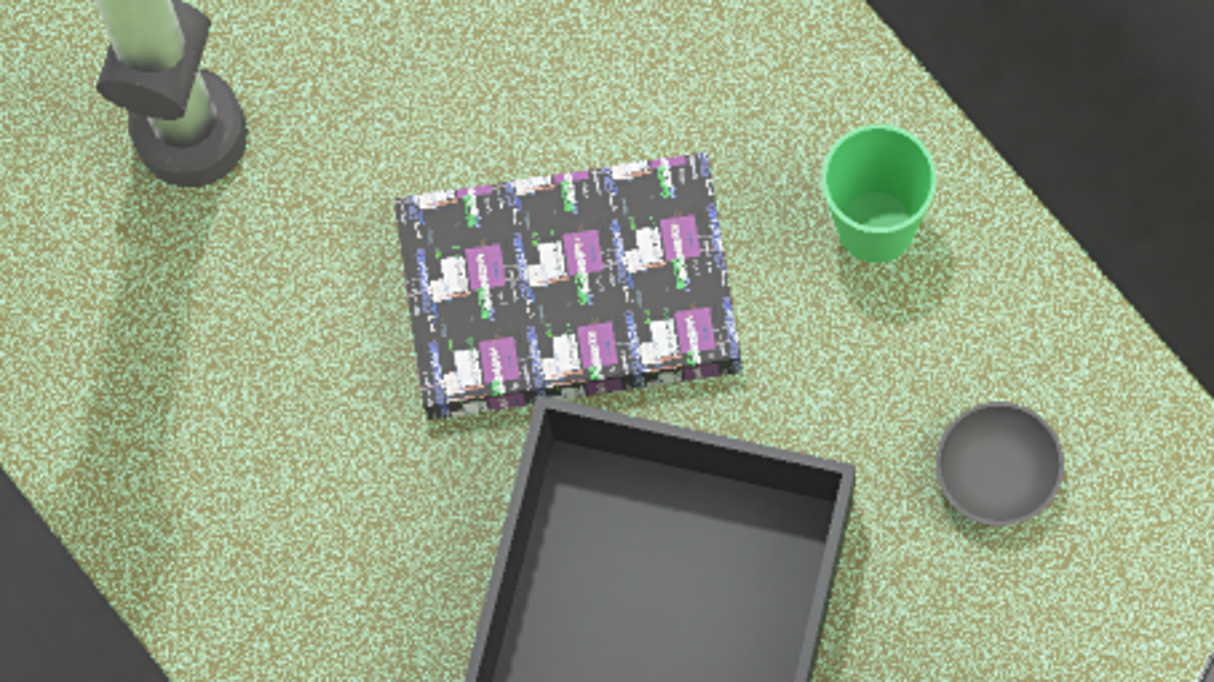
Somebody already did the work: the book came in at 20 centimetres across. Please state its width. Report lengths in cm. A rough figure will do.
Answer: 20 centimetres wide.
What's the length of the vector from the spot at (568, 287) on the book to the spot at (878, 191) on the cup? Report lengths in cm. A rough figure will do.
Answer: 21 centimetres
